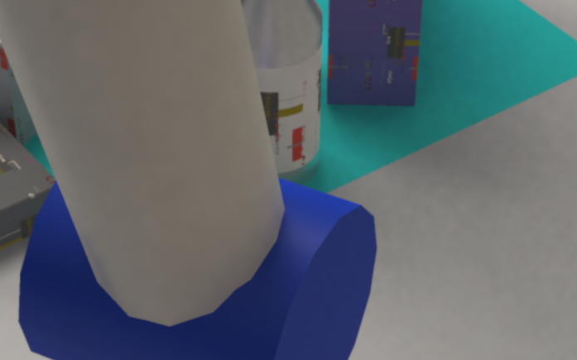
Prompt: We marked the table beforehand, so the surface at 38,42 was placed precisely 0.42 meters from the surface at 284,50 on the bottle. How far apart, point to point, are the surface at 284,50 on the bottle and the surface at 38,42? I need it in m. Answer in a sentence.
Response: The distance from the surface at 284,50 on the bottle to the surface at 38,42 is 0.42 meters.

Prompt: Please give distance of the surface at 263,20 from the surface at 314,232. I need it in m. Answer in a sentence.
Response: Measured in 3D, the distance from the surface at 263,20 to the surface at 314,232 is 0.3 meters.

